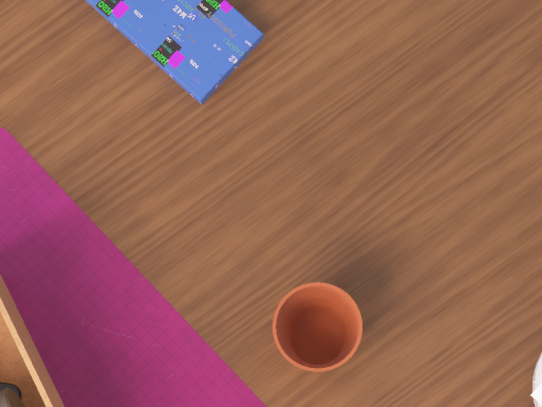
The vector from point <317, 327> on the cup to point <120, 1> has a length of 1.2 ft.
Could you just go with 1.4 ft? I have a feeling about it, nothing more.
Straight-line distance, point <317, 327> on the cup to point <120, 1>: 1.2 ft.
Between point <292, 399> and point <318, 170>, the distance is 0.7 ft.
